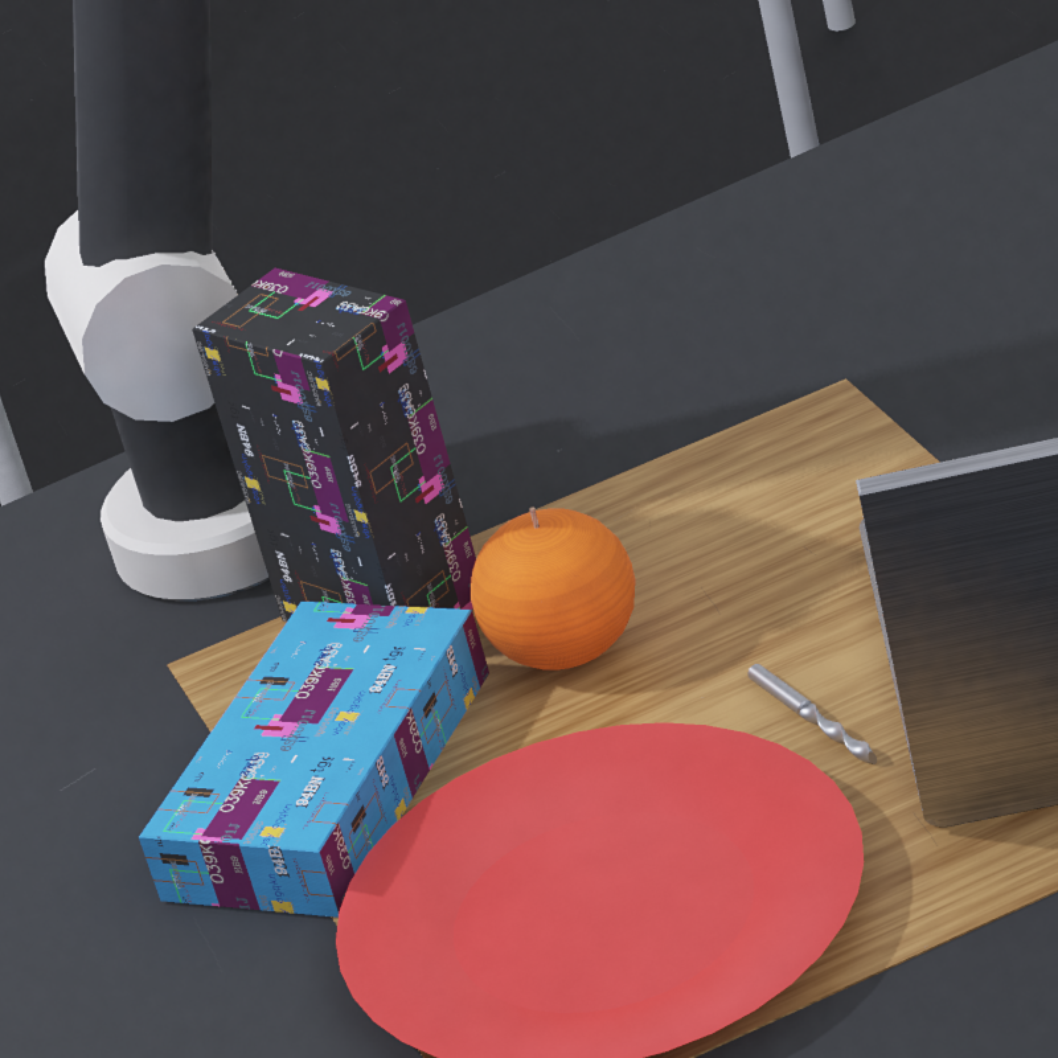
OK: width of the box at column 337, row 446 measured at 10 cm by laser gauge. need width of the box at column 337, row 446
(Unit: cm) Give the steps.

Real span ≈ 10.0 cm (from the question)
No estimate is needed, so the answer is 10.0 cm.
